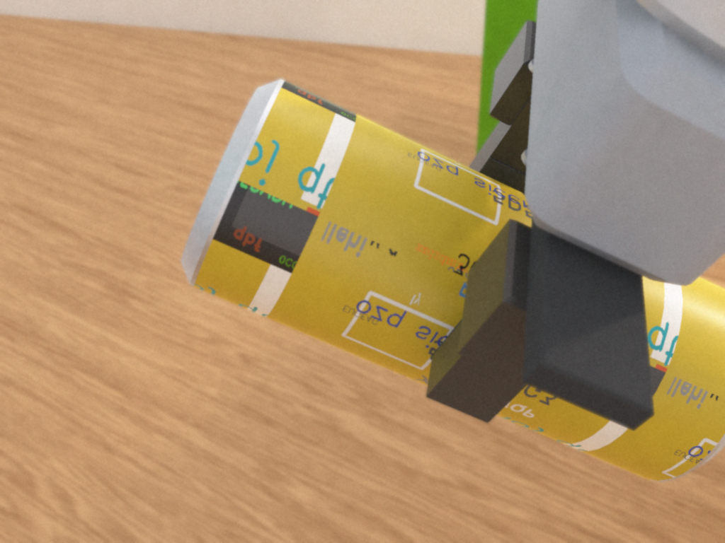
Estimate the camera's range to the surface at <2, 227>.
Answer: 216.9 cm
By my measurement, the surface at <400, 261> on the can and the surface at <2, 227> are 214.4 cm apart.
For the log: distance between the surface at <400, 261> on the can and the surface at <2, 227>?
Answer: 214.4 cm
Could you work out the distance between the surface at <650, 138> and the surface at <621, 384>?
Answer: 3.6 cm
